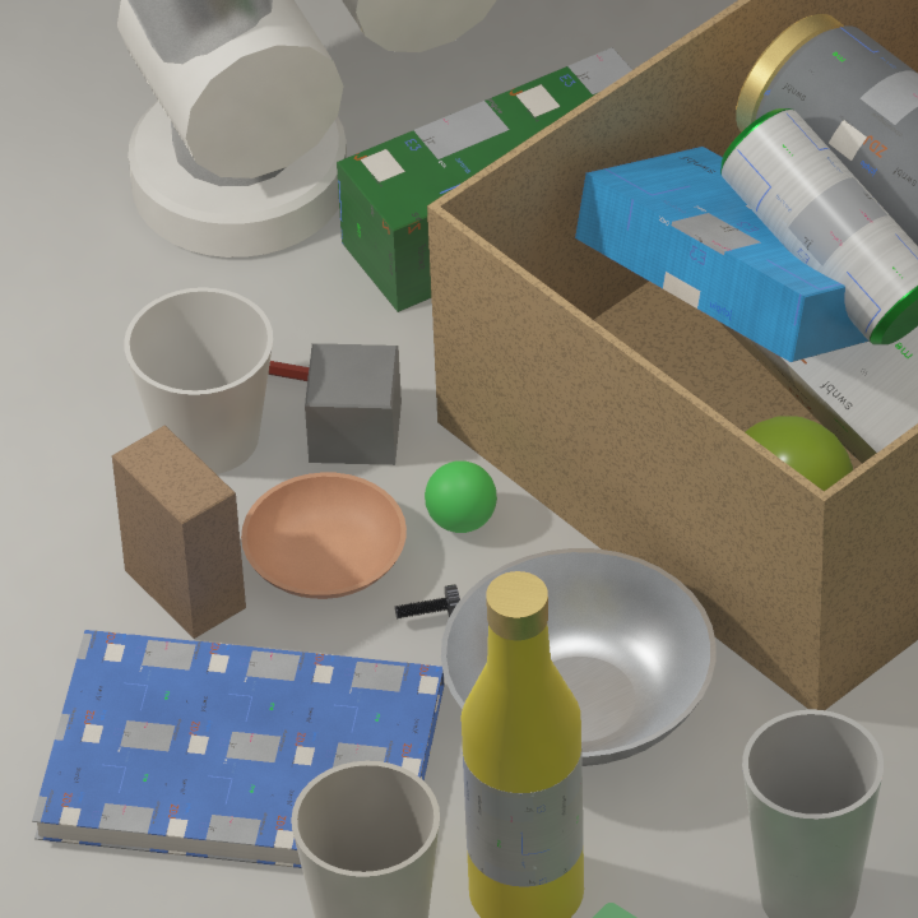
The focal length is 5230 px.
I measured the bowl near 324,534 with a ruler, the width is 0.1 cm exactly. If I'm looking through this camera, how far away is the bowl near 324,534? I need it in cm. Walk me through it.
0.1 cm can't be right, so I'll go by the picture.
True size: about 8.9 cm
Opposite edges: (241, 536), (404, 536)
Size in the image = 404 - 241 = 163 px
Depth = focal length * true size / size in the image = 5230 * 8.9 / 163 = 285.6 cm
